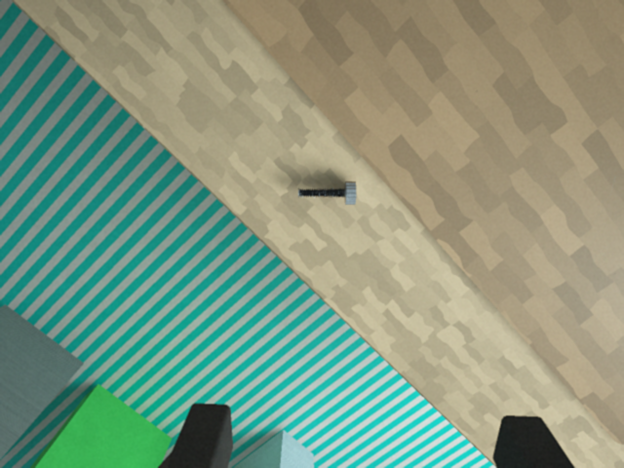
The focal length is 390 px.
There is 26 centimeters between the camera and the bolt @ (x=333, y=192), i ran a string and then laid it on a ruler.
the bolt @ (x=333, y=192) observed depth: 26 centimeters
